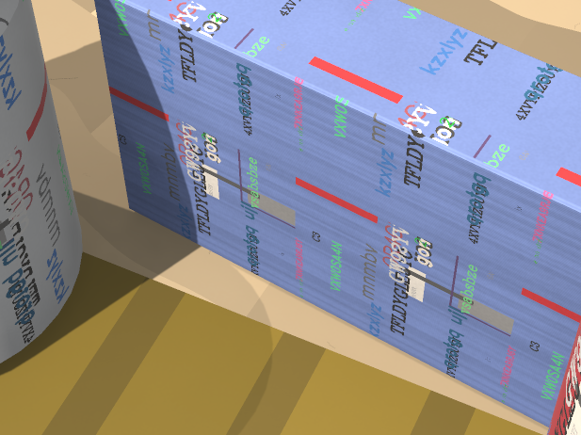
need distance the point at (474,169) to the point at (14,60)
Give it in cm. 10.1 cm
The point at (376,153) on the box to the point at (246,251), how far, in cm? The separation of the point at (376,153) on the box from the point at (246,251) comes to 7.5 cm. 7.5 cm
